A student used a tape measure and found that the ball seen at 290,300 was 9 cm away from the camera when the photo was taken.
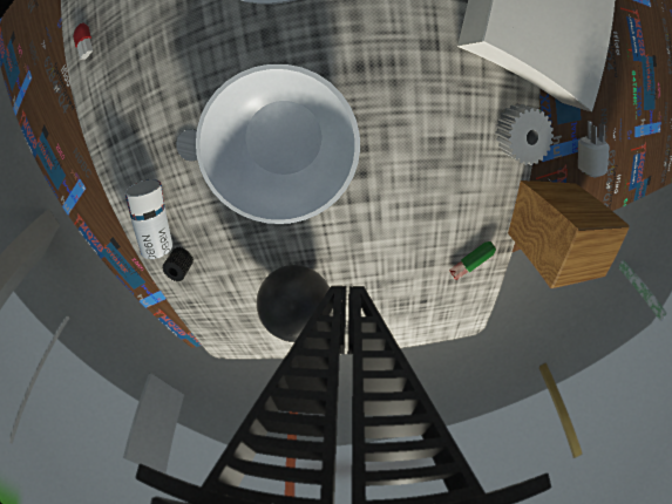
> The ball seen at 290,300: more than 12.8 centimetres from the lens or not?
no
